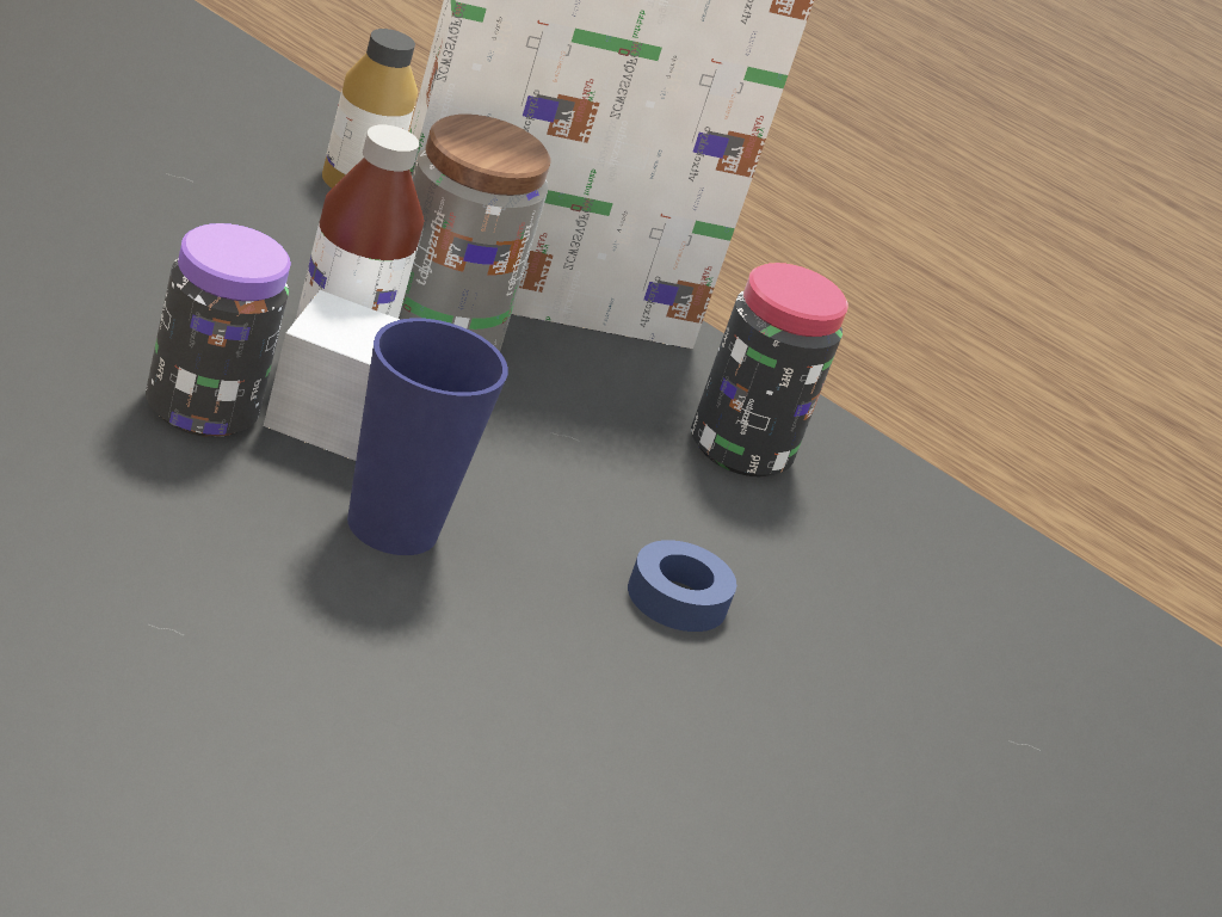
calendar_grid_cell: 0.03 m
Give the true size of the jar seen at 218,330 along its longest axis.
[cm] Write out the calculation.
Depth: about 137.0 cm
Endpoints: (193, 434), (242, 227)
Span in the image = sqrt((242 - 193)^2 + (434 - 227)^2) = 213 px
Focal length: about 2470 px
Real span = depth * span in the image / focal length = 137.0 * 213 / 2470 = 11.8 cm
